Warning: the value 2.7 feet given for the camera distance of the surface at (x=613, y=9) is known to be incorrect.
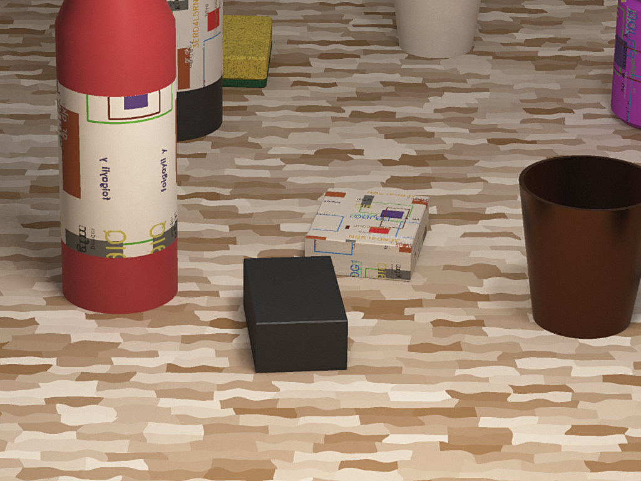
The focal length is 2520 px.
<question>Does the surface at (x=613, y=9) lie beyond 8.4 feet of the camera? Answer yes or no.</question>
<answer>No.</answer>
